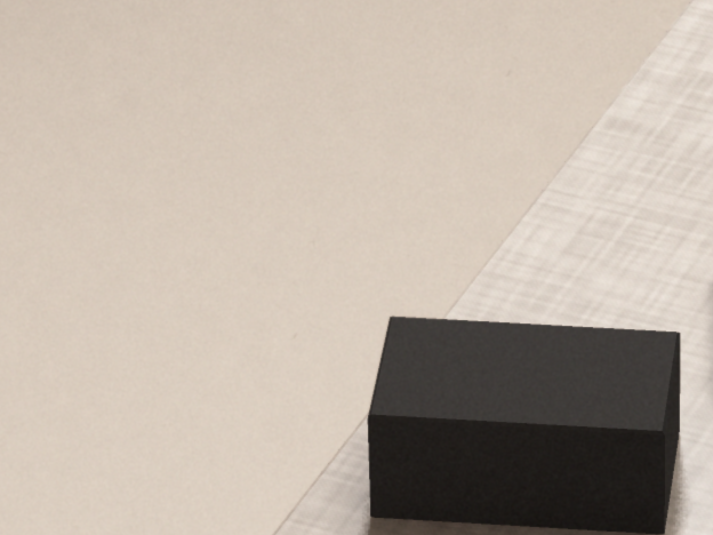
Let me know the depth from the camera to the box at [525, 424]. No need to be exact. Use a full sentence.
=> Relative to the camera, the box at [525, 424] sits at a depth of 5 feet.
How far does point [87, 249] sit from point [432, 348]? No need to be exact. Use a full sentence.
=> A string stretched from point [432, 348] to point [87, 249] would measure 5 feet.
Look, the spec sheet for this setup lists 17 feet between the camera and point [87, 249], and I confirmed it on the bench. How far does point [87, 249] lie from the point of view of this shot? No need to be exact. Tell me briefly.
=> In camera coordinates, point [87, 249] has a depth of 17 feet.
